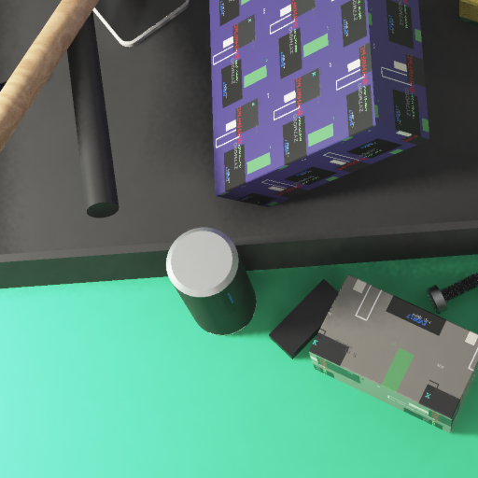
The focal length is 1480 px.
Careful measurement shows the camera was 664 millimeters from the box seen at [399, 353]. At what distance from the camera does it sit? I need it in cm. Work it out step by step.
Distance ≈ 66.4 cm (from the question)
Answer: 66.4 cm
